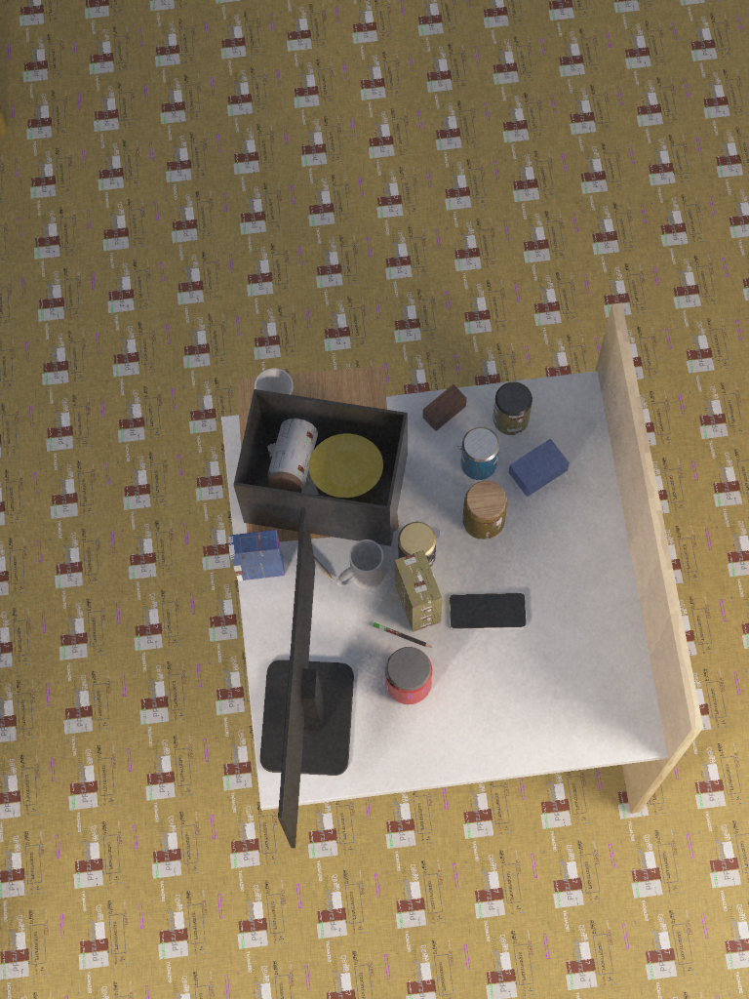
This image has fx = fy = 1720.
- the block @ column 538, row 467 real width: 0.07 meters
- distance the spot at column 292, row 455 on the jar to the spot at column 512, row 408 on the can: 0.45 meters
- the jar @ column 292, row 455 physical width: 0.07 meters
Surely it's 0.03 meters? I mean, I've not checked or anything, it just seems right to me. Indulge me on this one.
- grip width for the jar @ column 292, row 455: 0.07 meters
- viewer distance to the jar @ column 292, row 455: 3.33 meters
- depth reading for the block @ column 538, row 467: 3.44 meters
